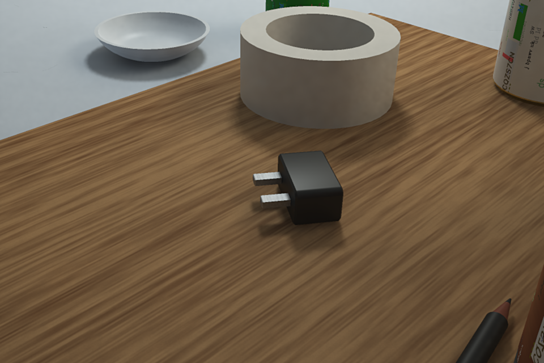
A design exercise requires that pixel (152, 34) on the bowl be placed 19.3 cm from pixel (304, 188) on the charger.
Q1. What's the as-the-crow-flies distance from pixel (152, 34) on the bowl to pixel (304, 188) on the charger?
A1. 29.5 cm

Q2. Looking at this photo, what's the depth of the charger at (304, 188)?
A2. 33.8 cm

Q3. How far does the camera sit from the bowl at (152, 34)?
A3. 57.4 cm

